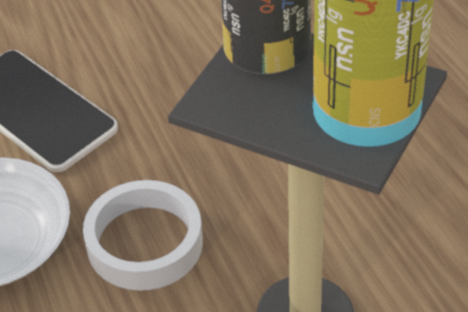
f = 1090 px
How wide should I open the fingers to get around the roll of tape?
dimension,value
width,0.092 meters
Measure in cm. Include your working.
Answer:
Physical span = 9.2 cm (your figure)
No estimate is needed, so the answer is 9.2 cm.
